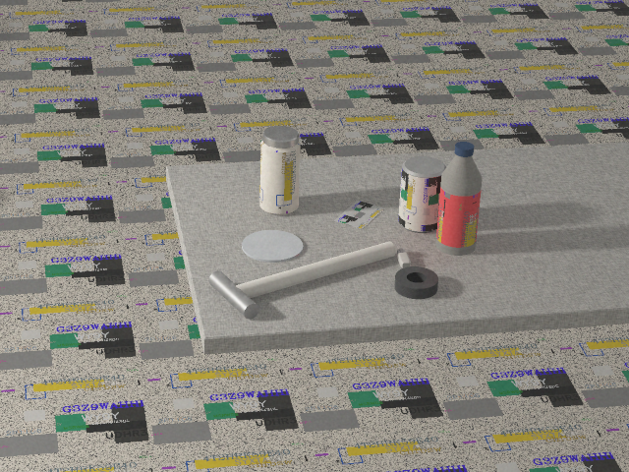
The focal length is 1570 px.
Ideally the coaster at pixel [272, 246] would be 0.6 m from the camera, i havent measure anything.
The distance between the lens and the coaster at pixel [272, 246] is 2.6 m.
